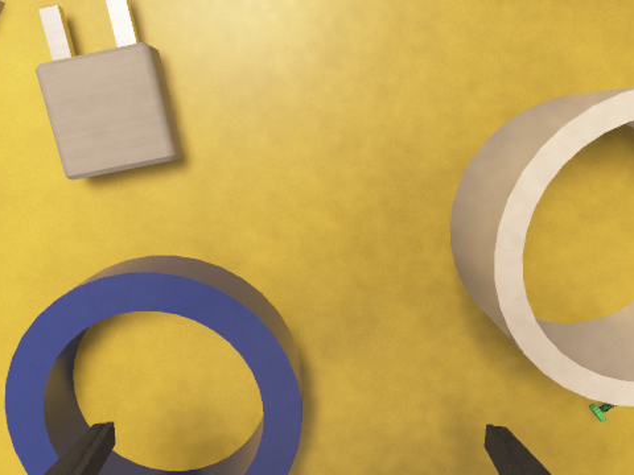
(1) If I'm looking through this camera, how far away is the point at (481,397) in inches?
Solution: 8.3
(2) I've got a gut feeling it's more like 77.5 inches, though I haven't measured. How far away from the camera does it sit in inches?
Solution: 8.3
